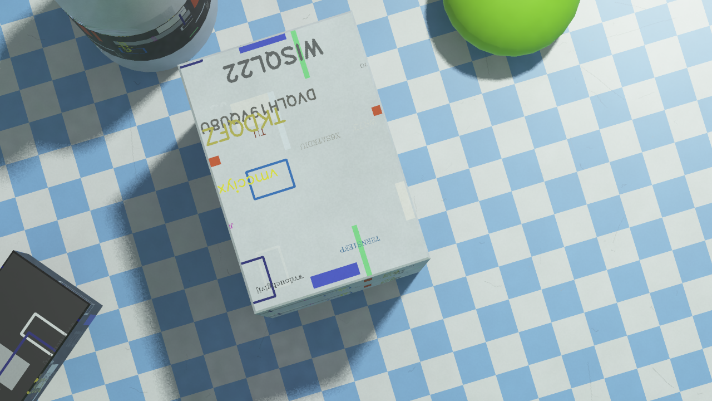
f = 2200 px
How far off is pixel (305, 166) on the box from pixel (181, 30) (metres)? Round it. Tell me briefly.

About 0.12 metres, straight-line.

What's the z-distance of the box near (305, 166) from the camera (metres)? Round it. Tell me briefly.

Roughly 0.81 metres from the viewpoint.

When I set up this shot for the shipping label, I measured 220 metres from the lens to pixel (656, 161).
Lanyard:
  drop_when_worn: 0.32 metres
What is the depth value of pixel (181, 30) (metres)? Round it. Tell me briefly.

The camera is 0.9 metres from pixel (181, 30).

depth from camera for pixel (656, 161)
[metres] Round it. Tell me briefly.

Roughly 0.97 metres. The 220 metres figure must have the wrong number or unit.

